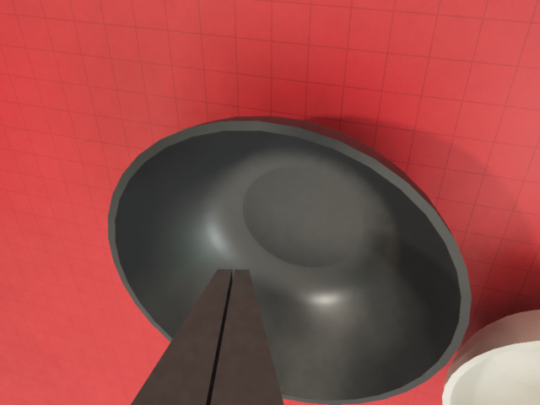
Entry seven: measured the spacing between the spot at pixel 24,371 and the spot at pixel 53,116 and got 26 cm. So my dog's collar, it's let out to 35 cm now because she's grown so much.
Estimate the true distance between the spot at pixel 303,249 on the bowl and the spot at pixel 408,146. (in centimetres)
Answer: 7
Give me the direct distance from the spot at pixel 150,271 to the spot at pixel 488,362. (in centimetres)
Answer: 16.2
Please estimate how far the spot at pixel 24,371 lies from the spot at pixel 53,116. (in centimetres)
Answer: 26
